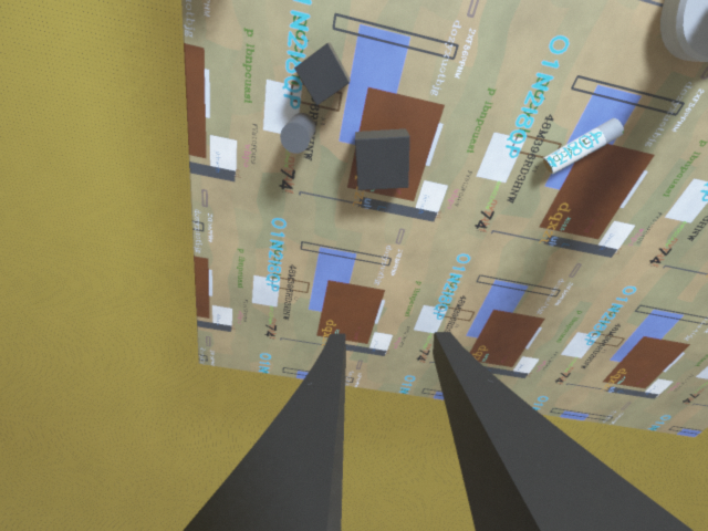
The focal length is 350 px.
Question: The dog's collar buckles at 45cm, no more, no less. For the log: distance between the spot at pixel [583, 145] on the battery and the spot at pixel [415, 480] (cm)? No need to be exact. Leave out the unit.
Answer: 271

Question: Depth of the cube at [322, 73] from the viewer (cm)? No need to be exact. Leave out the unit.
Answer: 28

